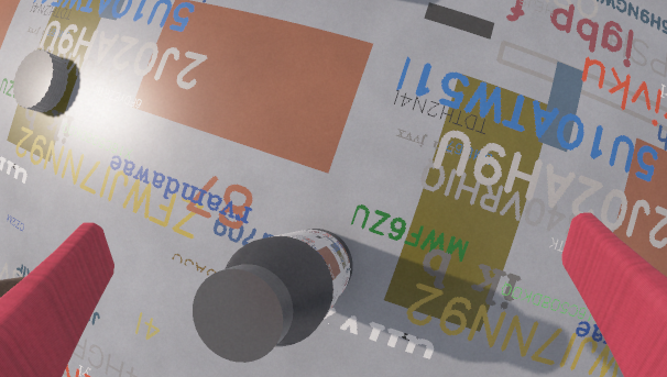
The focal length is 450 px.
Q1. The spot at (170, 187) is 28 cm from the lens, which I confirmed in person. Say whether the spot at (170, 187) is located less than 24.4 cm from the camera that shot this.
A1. No

